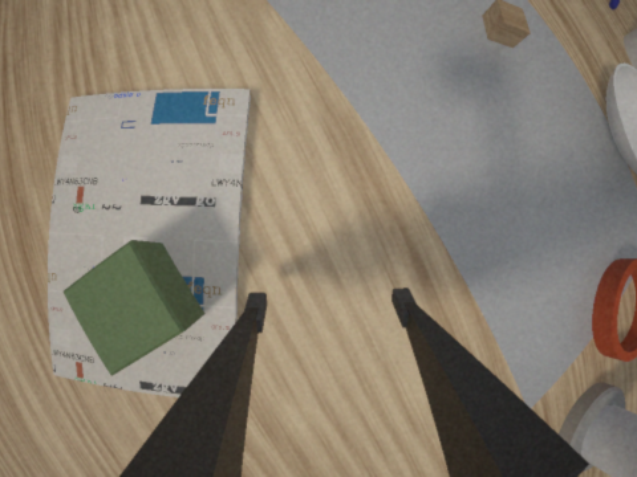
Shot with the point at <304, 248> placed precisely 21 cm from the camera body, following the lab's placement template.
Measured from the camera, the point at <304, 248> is 21 cm away.
